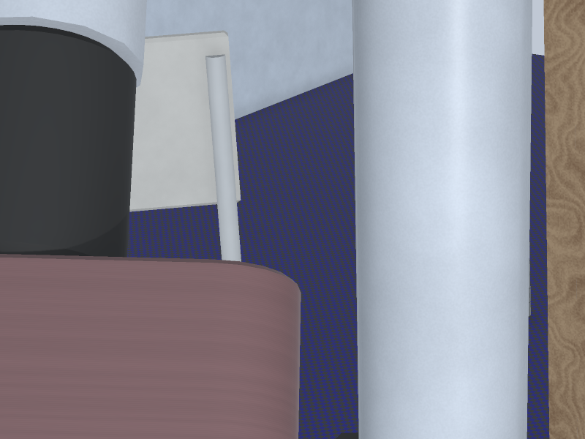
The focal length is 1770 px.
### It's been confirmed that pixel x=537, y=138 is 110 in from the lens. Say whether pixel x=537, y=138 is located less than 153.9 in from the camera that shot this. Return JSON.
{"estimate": true}

